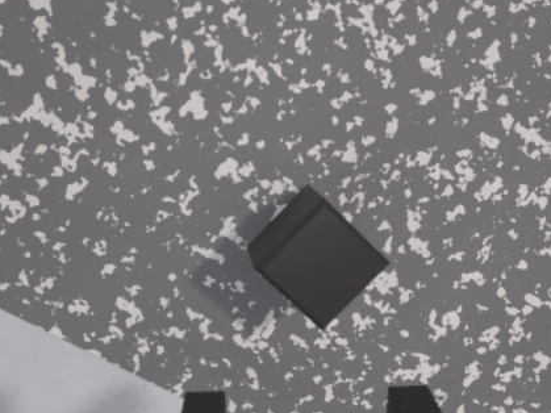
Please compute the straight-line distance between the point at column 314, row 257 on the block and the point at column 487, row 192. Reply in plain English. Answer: A straight line from the point at column 314, row 257 on the block to the point at column 487, row 192 would be 6.2 cm long.
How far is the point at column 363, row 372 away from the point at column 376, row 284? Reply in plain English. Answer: Measured point to point, the point at column 363, row 372 and the point at column 376, row 284 are 2.8 cm apart.
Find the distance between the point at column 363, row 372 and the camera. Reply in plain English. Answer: The distance between the lens and the point at column 363, row 372 is 18.7 cm.
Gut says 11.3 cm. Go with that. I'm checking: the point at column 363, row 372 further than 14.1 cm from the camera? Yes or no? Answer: Yes
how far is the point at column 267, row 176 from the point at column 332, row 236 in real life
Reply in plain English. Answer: The distance from the point at column 332, row 236 to the point at column 267, row 176 is 3 cm.
